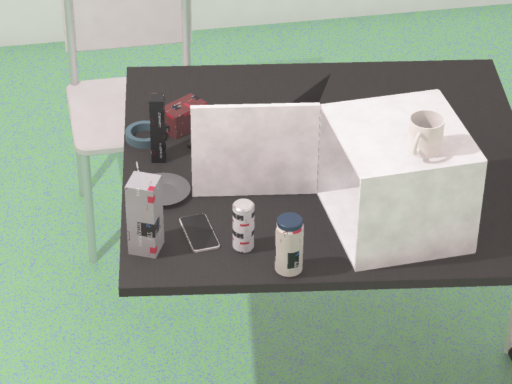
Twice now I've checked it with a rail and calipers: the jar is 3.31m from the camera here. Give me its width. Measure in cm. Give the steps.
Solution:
Depth ≈ 331.0 cm (your figure)
Edges: (275, 244), (302, 245)
Apparent size = √((302 - 275)² + (245 - 244)²) = 27 px
Focal length ≈ 1400 px
Physical size = depth × apparent size / focal length = 331.0 × 27 / 1400 = 6.4 cm
